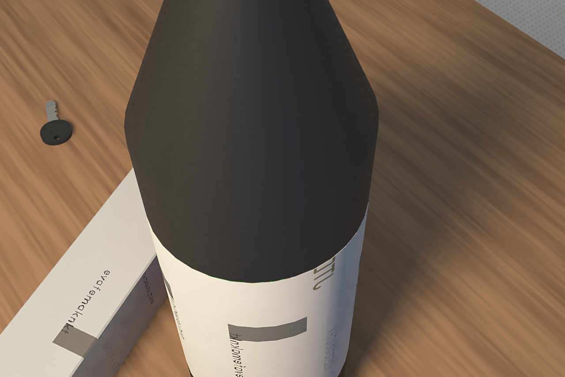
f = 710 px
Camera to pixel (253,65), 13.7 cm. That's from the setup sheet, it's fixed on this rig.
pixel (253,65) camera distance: 13.7 cm
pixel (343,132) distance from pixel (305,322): 6.7 cm
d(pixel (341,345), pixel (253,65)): 12.6 cm
